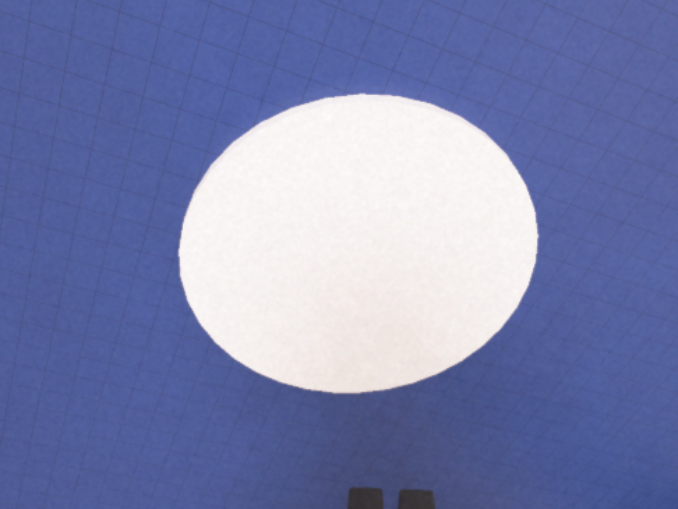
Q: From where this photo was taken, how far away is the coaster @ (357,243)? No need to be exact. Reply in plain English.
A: The depth of the coaster @ (357,243) is 19 cm.
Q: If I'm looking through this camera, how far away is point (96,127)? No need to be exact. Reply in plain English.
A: The depth of point (96,127) is 17 cm.
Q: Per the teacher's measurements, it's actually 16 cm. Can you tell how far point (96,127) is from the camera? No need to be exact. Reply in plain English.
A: Point (96,127) sits 16 cm from the camera.
